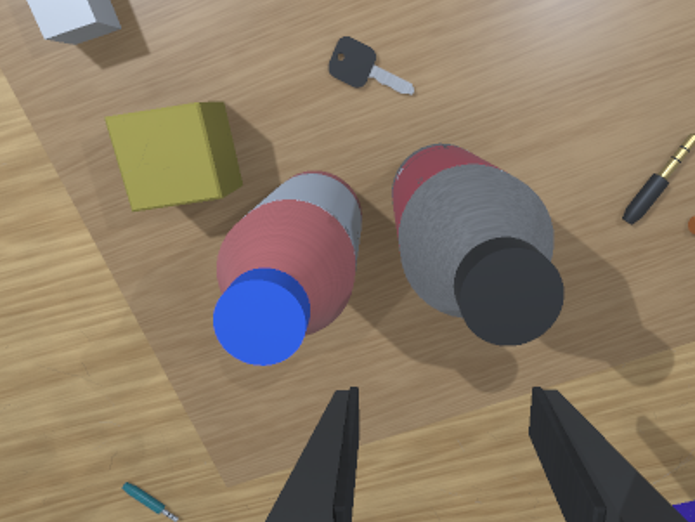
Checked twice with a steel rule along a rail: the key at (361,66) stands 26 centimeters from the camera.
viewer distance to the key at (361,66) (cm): 26
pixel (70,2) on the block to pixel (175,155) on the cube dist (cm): 7.7
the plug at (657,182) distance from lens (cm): 26.1
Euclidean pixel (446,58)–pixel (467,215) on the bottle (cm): 13.9
